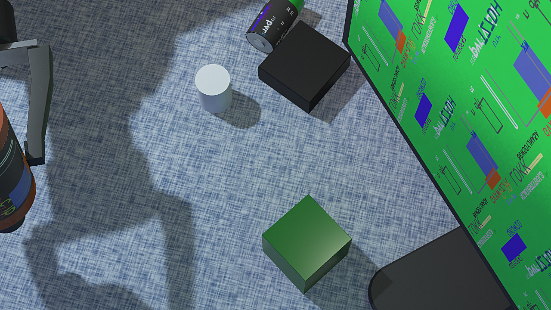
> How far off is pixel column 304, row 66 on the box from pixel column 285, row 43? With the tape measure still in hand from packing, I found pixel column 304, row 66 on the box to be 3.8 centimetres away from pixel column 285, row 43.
3.8 centimetres
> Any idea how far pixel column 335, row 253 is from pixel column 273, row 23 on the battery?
29.8 centimetres
